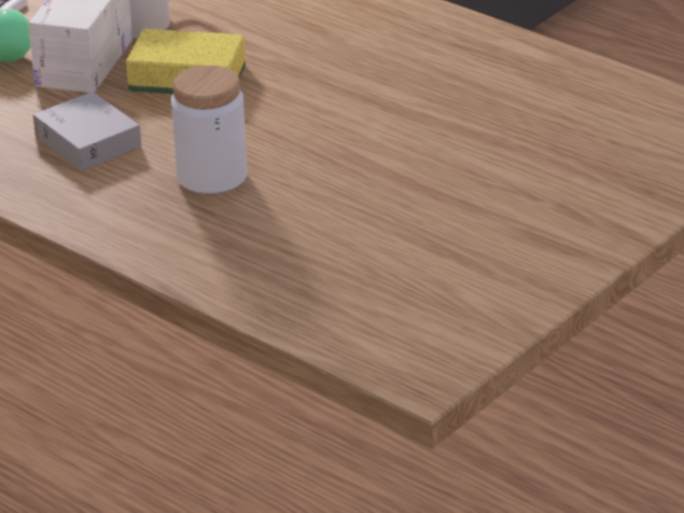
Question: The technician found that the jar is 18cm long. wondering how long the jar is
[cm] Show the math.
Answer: True size ≈ 18.0 cm, as given
So the length is 18.0 cm.
